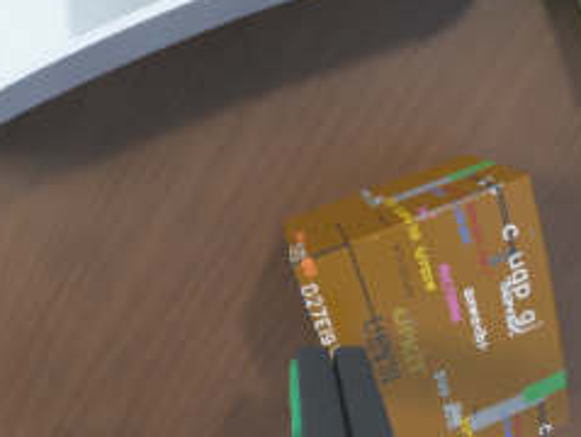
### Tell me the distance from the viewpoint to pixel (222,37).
Approximately 0.121 metres

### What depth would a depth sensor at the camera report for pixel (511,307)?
Approximately 0.101 metres

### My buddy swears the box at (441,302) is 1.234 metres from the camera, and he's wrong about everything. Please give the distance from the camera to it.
Approximately 0.1 metres

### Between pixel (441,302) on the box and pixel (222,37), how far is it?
Approximately 0.079 metres

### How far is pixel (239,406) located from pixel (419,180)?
Approximately 0.08 metres

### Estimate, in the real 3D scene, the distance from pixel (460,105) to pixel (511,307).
Approximately 0.054 metres

